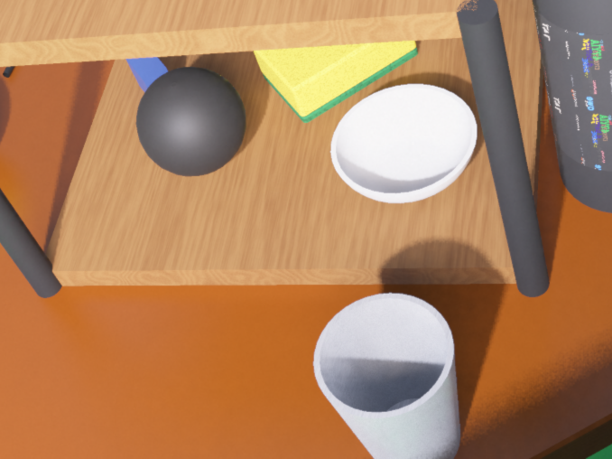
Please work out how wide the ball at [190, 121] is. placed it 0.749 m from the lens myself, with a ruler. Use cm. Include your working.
Depth ≈ 74.9 cm (your figure)
Edges: (136, 121), (245, 121)
Apparent size = 245 - 136 = 109 px
Focal length ≈ 1230 px
Real size = depth · apparent size / focal length = 74.9 · 109 / 1230 = 6.6 cm
